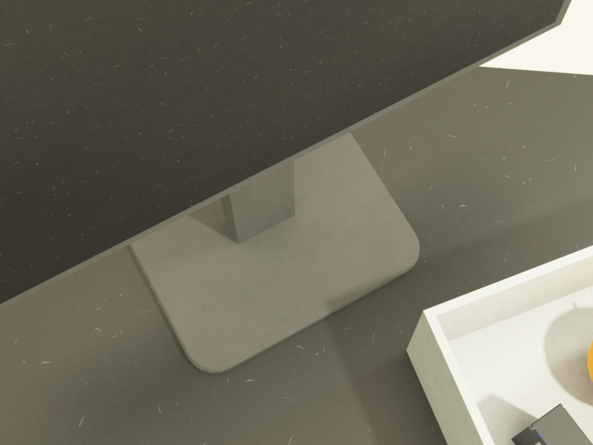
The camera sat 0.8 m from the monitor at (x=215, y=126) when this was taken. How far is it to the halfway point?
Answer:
0.4 m.
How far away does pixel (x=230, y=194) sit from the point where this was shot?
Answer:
0.977 m.
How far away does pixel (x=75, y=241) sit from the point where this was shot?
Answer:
0.851 m.
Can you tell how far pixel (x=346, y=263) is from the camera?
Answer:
1.107 m.
